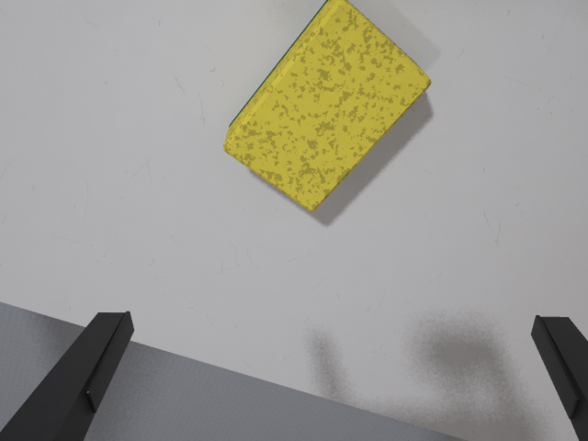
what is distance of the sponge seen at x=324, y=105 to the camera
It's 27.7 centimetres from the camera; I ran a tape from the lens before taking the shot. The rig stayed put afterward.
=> 27.7 centimetres
